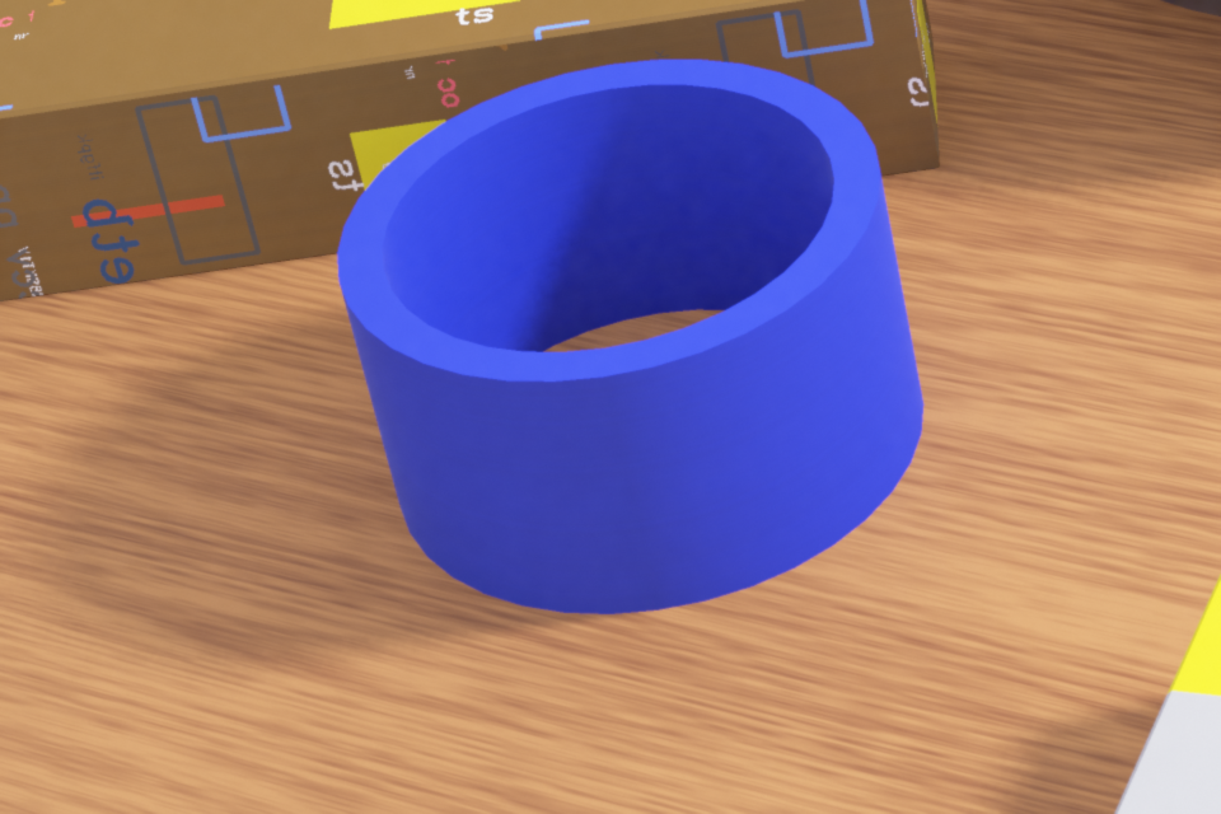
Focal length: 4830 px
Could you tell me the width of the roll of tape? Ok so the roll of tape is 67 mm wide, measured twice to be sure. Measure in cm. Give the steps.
Physical size = 6.7 cm (given)
Answer: 6.7 cm
